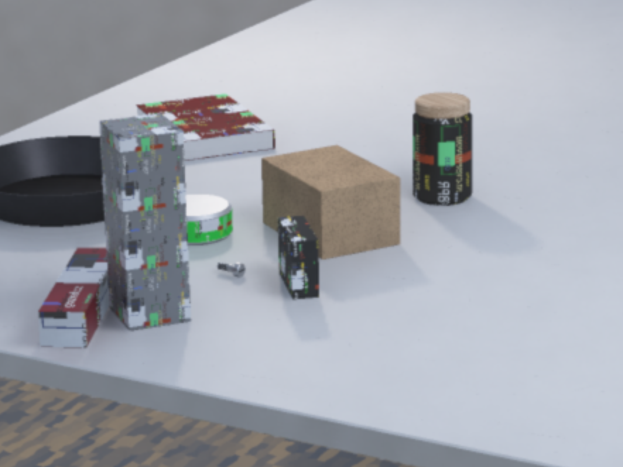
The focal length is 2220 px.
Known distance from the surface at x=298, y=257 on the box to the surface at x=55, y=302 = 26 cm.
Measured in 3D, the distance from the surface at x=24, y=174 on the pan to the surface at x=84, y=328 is 56 cm.
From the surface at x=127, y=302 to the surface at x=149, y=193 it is 11 cm.
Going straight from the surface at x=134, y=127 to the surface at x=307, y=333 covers 27 cm.
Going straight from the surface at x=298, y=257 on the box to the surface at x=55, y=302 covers 26 cm.
